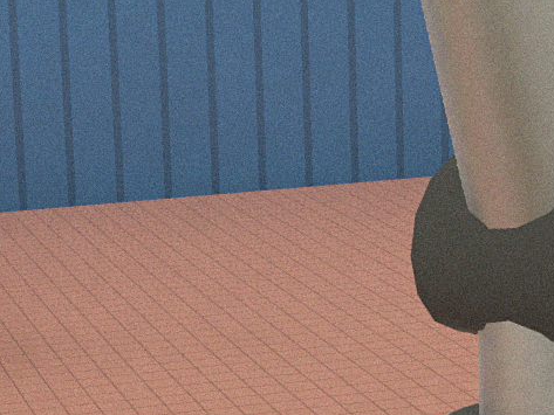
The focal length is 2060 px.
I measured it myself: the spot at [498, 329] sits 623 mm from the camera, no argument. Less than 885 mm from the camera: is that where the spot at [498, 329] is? yes
